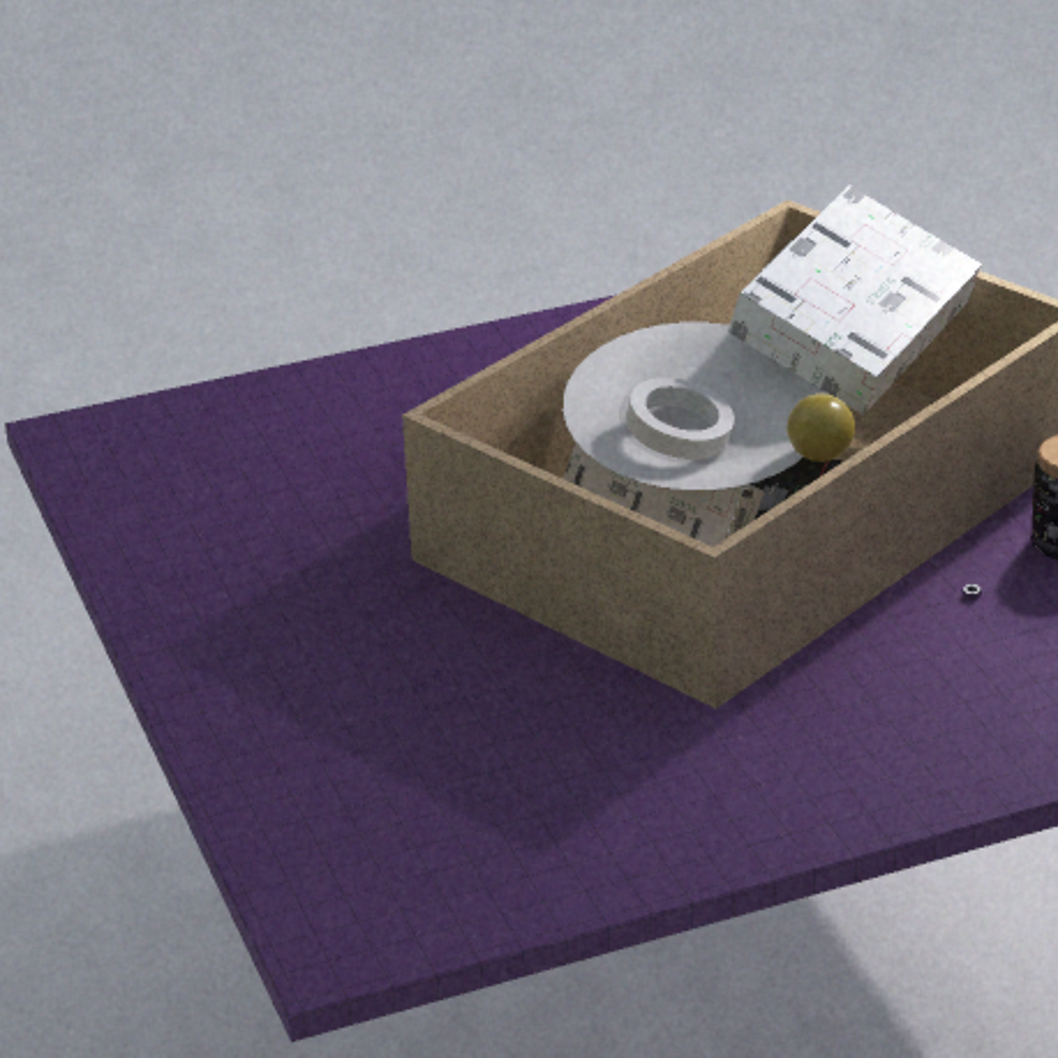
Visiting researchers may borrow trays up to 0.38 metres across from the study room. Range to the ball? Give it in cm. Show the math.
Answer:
True size ~ 6.3 cm
Edges: (788, 427), (853, 427)
Size in the image = 853 - 788 = 65 px
Focal length ~ 3220 px
Distance from the camera = focal length * true size / size in the image = 3220 * 6.3 / 65 = 312.1 cm
